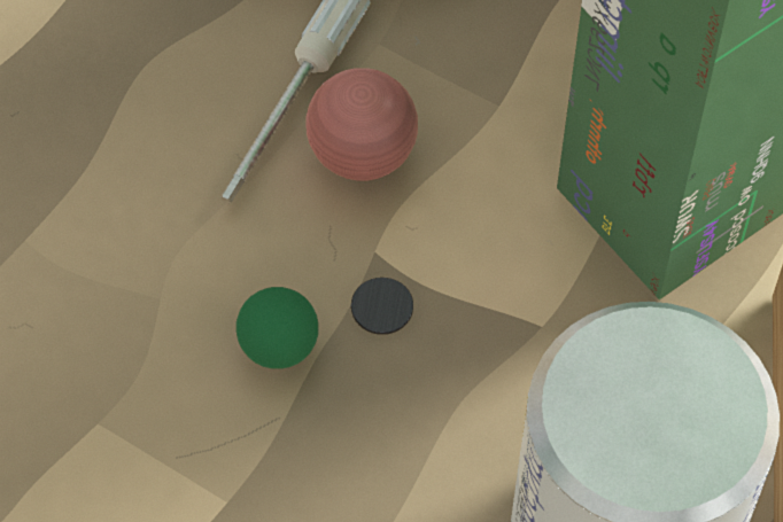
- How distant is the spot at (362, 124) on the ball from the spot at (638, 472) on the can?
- 197 mm.
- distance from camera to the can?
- 660 mm.
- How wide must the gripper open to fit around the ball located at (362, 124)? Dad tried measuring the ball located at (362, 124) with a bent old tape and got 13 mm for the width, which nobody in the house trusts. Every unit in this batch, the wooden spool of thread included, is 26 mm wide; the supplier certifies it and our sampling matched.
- 39 mm.
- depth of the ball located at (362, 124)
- 796 mm.
